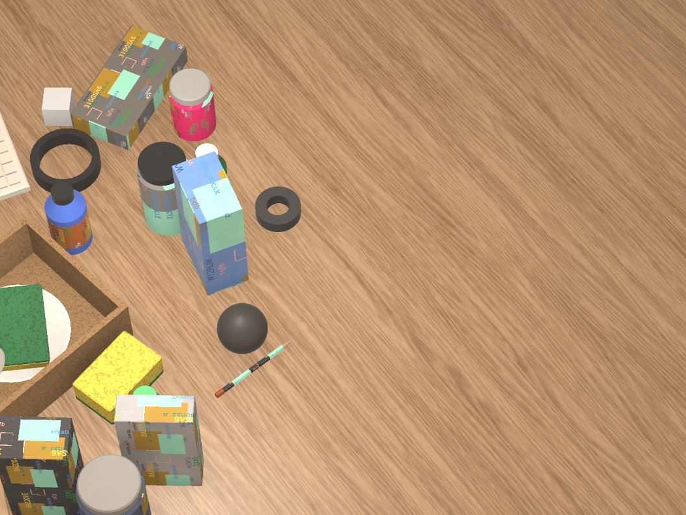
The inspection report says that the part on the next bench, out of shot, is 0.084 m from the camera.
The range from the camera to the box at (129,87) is 2.8 m.
